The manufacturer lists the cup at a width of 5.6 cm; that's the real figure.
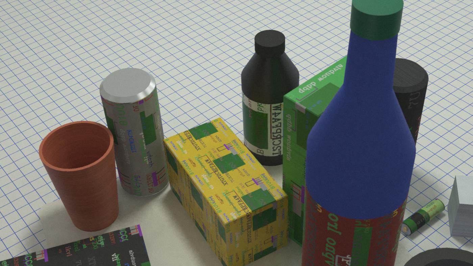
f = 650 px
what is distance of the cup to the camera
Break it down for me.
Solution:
Actual span ≈ 5.6 cm (given)
Edge pixels: (56, 190), (114, 160)
Apparent span = √((114 - 56)² + (190 - 160)²) = 65 px
Distance from the camera = focal length × actual span / apparent span = 650 × 5.6 / 65 = 56.0 cm
